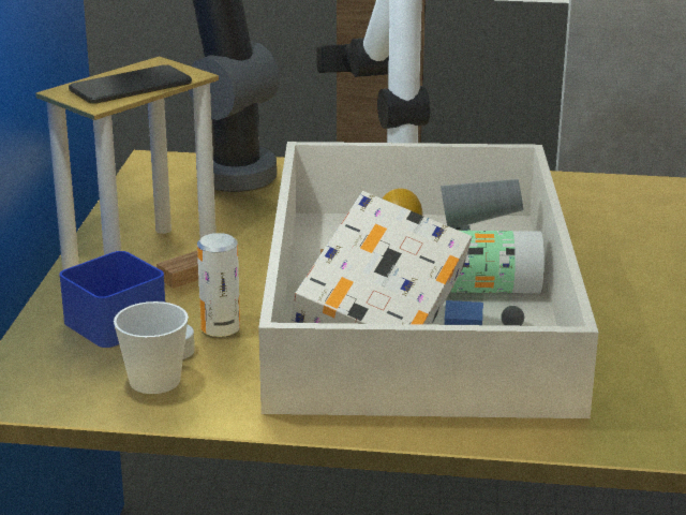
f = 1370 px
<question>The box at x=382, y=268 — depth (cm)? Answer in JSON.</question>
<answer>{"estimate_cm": 172}</answer>
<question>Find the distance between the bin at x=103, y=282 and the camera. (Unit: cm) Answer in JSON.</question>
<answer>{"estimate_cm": 190}</answer>
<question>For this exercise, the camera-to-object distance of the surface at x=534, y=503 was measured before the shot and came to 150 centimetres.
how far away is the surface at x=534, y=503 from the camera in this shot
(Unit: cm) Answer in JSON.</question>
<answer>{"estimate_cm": 150}</answer>
